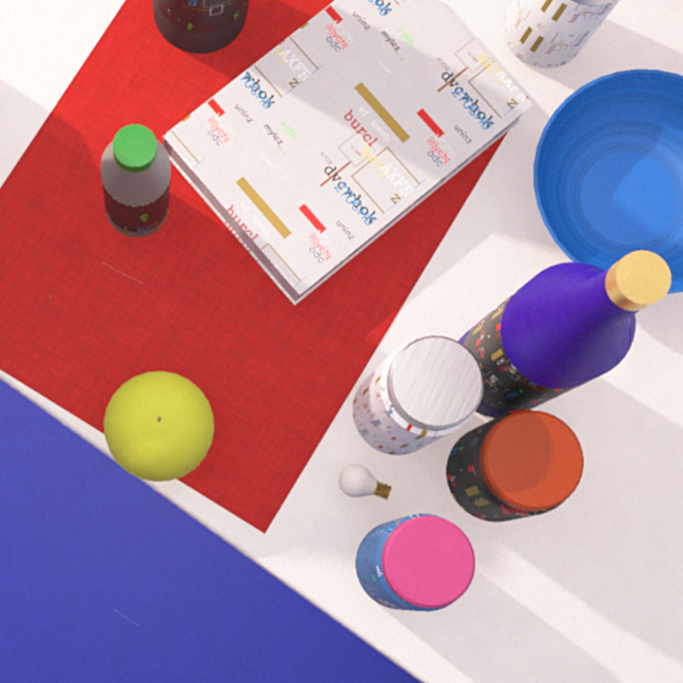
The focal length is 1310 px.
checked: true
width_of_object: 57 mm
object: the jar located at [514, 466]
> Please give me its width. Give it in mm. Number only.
57
